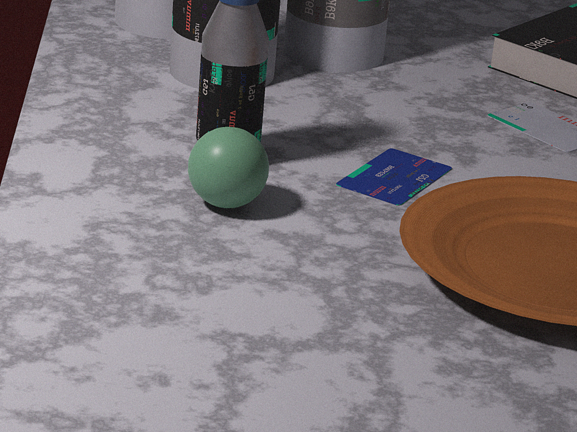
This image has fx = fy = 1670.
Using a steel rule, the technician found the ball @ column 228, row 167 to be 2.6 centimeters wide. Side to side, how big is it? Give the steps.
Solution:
True size ≈ 2.6 cm (from the question)
There's nothing to calculate: the width is 2.6 cm.
